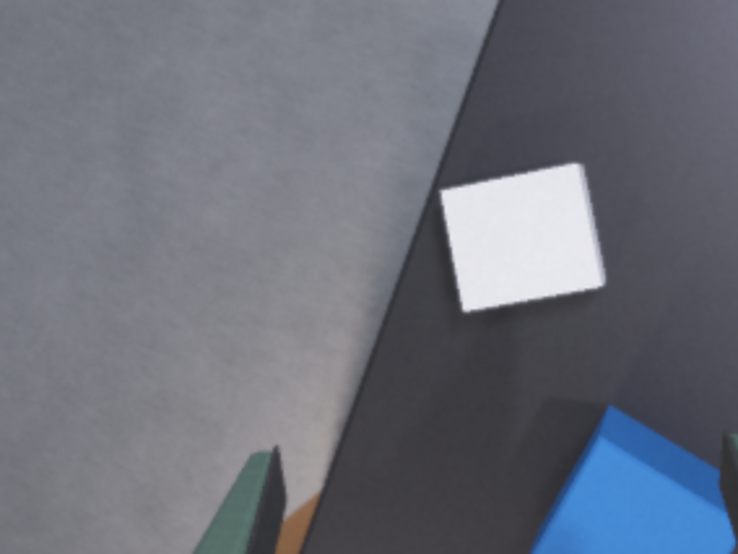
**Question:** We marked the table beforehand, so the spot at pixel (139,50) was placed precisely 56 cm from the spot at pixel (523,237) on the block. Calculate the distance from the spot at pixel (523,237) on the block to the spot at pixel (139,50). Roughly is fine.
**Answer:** 56 cm

